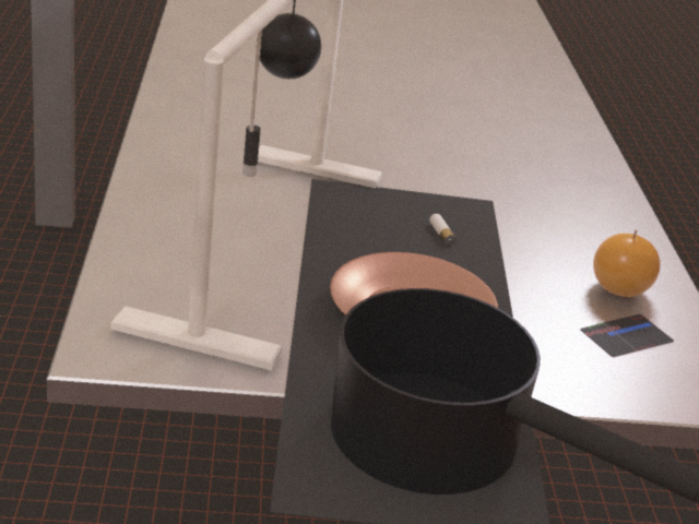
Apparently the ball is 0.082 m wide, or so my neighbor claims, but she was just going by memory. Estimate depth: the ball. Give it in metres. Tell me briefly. The camera is 1.139 m from the ball.
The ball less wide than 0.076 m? yes
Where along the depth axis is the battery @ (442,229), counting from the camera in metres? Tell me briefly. That's 1.314 m.
